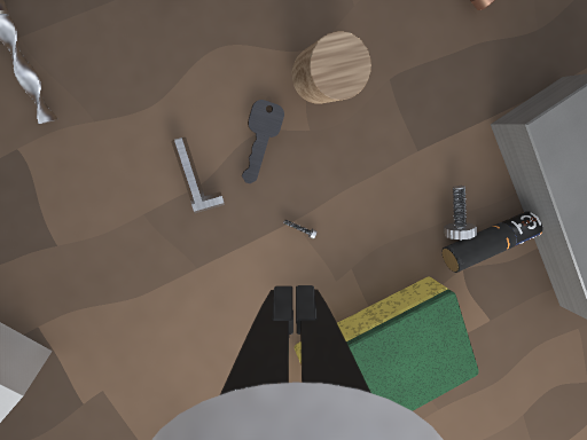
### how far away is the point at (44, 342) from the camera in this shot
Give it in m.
0.222

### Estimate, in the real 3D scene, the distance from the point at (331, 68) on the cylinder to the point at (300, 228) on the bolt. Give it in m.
0.093

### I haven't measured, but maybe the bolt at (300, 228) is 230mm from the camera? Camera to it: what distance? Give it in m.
0.237

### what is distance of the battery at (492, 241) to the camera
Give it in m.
0.256

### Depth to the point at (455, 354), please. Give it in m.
0.255

